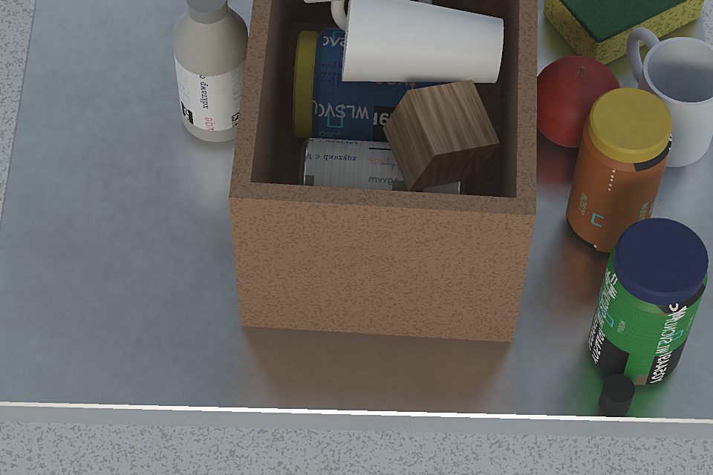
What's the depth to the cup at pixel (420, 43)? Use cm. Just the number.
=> 119.9
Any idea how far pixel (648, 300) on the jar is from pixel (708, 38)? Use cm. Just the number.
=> 125.8
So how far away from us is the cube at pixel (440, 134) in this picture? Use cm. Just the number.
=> 119
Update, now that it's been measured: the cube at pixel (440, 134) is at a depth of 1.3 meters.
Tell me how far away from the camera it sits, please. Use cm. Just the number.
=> 130
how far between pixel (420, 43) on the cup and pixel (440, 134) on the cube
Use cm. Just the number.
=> 7.3
